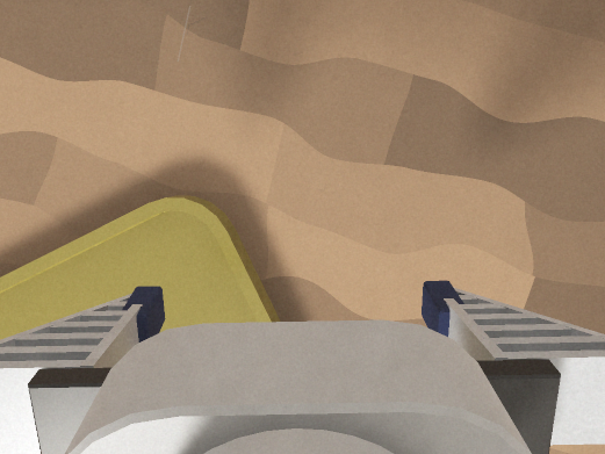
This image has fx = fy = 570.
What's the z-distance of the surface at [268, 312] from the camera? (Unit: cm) 19.3
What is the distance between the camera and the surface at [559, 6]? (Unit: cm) 18.2
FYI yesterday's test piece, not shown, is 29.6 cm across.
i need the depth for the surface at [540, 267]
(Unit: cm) 19.2
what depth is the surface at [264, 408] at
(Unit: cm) 7.4
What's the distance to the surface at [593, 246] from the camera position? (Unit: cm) 19
